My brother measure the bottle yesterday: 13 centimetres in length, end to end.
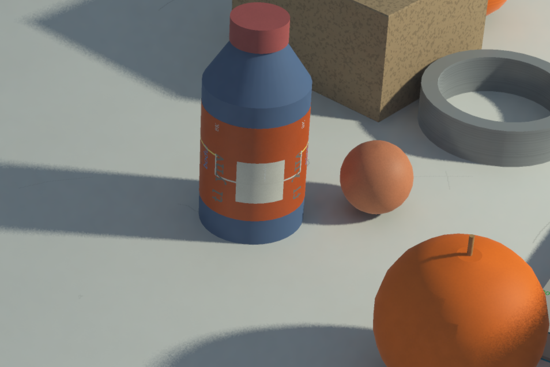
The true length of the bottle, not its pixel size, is 13 centimetres.
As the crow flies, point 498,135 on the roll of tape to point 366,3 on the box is 11 centimetres.
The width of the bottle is 5.6 centimetres.
